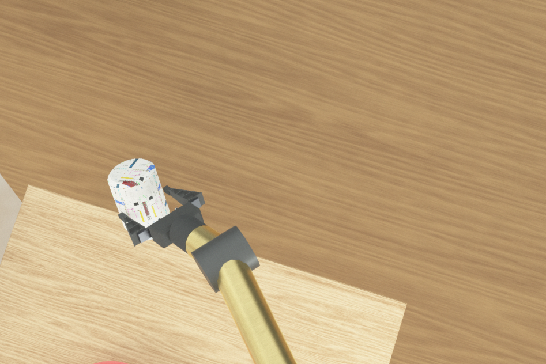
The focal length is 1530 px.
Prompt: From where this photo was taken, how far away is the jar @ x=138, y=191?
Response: 8.1 feet.

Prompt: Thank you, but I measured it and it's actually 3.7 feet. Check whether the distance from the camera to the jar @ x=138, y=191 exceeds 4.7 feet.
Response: No.

